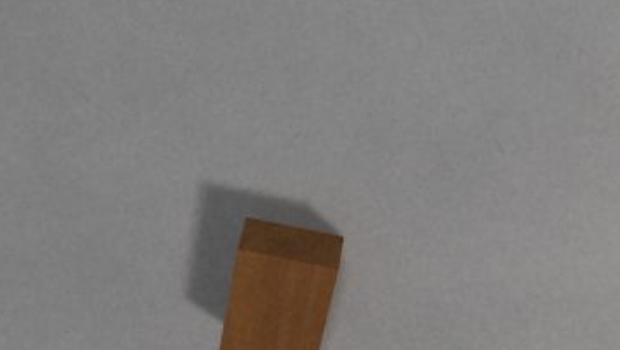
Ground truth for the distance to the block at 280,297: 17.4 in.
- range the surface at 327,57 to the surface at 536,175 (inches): 3.3
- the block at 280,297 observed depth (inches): 17.4
